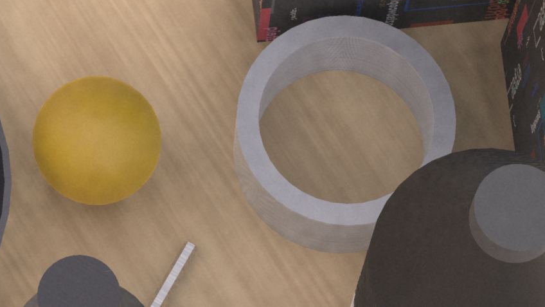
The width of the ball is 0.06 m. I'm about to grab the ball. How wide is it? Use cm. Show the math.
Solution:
True span = 6.0 cm (as stated)
No estimate is needed, so the answer is 6.0 cm.
